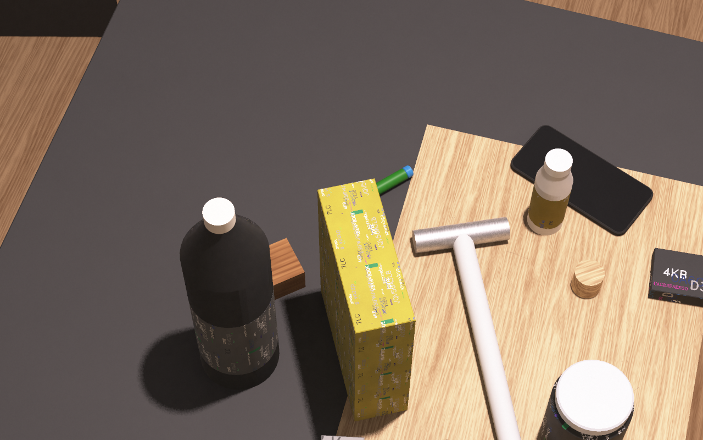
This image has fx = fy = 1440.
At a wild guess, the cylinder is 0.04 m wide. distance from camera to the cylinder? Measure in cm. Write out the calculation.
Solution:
True size ≈ 3.4 cm
Opposite edges: (573, 274), (602, 283)
Apparent size = √((602 − 573)² + (283 − 274)²) = 30 px
Distance = focal length × true size / apparent size = 1440 × 3.4 / 30 = 163.2 cm
